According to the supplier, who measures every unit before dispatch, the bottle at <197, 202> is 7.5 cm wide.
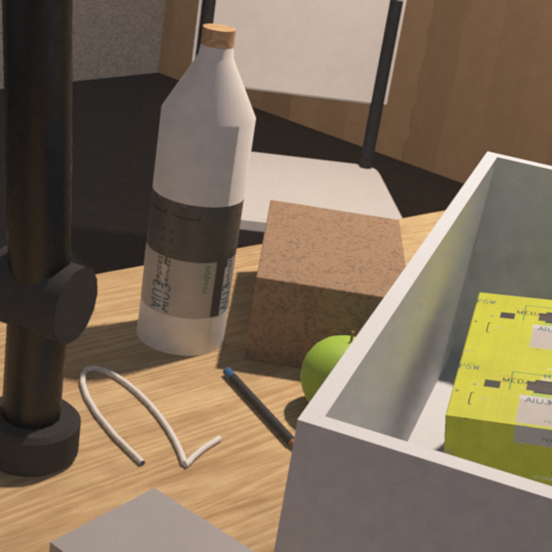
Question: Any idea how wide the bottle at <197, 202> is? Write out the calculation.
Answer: Real span ≈ 7.5 cm (your figure)
There's nothing to calculate: the width is 7.5 cm.
